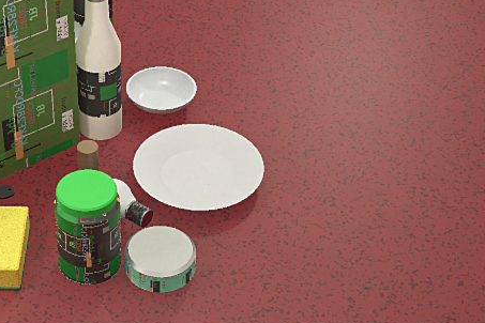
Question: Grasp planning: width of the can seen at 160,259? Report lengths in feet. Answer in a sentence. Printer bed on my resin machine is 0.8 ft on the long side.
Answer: The can seen at 160,259 measures 0.3 ft across.

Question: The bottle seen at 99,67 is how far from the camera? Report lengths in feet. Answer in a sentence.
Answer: The scene depth at the bottle seen at 99,67 is 4.7 ft.

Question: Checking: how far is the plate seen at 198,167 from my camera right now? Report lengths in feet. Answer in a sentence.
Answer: Relative to the camera, the plate seen at 198,167 sits at a depth of 4.8 ft.

